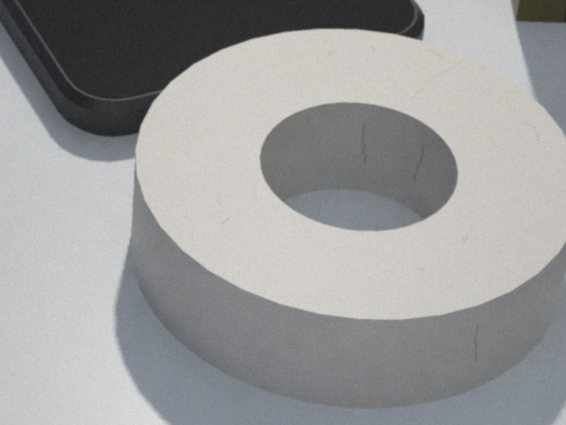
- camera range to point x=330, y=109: 0.43 metres.
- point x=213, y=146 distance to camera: 0.419 metres.
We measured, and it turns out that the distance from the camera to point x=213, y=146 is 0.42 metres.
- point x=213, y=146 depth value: 0.42 metres.
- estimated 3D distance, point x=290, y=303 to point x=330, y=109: 0.049 metres.
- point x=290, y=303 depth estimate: 0.394 metres.
